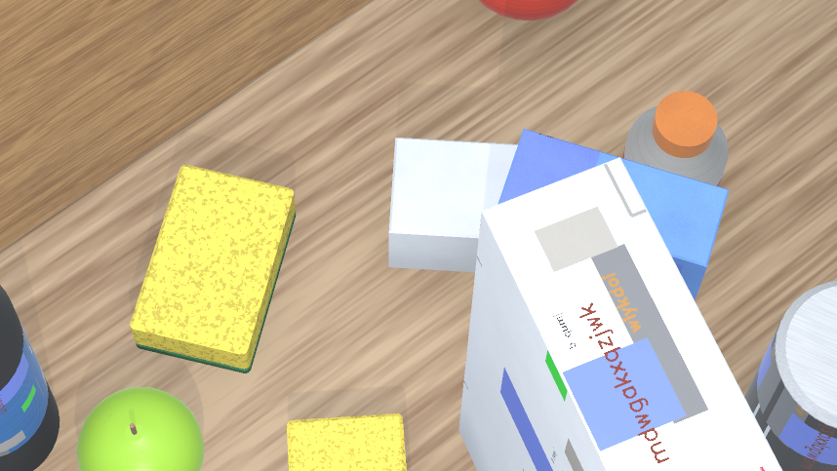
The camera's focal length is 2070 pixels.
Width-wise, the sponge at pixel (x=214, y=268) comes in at 6.4 cm.
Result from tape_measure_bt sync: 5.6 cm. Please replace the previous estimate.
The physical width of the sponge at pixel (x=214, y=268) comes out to 5.6 cm.
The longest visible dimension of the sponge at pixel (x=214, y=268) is 8.6 cm.
